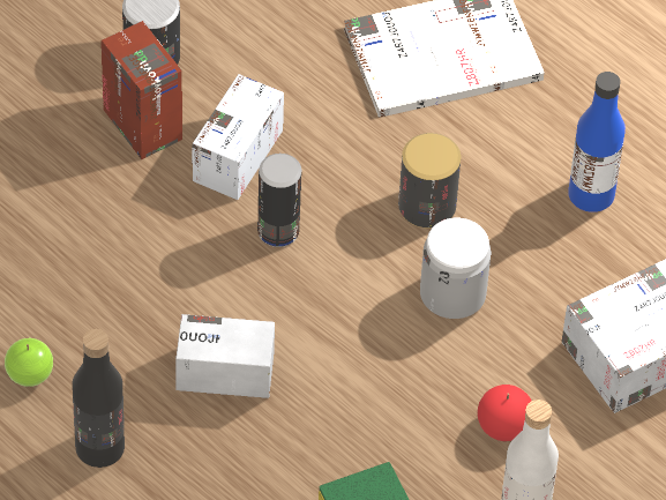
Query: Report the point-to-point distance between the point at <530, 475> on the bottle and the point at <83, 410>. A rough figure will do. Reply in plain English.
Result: About 53 centimetres.
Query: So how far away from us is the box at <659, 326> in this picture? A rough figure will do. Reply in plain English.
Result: Depth: 444 centimetres.
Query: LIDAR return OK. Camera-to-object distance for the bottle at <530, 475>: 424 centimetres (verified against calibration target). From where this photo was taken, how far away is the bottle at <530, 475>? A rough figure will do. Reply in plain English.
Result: It's 424 centimetres away.
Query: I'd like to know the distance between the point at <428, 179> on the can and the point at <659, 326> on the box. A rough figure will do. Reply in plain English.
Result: 34 centimetres
